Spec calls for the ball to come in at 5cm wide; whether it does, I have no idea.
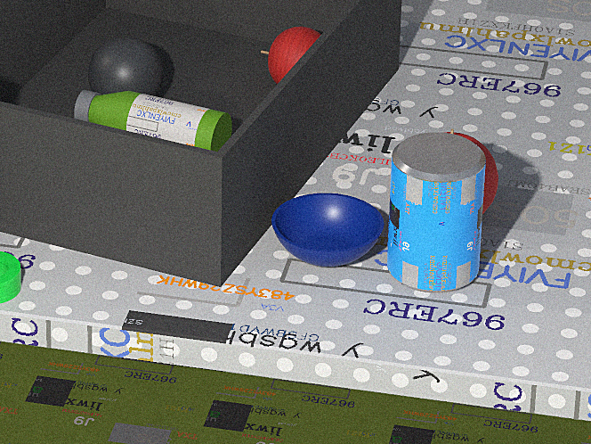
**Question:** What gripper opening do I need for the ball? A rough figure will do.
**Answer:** 6cm

